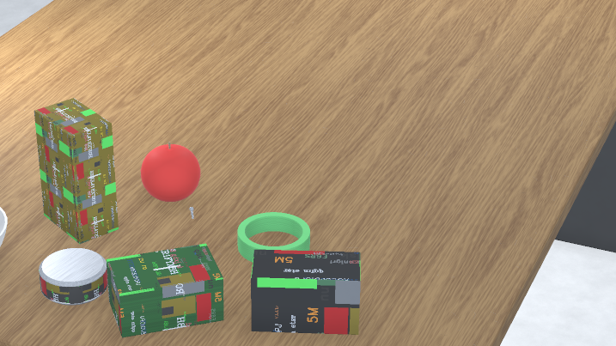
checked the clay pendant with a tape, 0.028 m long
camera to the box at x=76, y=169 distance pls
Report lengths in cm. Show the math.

Actual span ≈ 18.9 cm
Edges: (71, 99), (84, 242)
Apparent span = √((84 - 71)² + (242 - 99)²) = 144 px
Focal length ≈ 1410 px
Distance from the camera = focal length · actual span / apparent span = 1410 · 18.9 / 144 = 185.1 cm
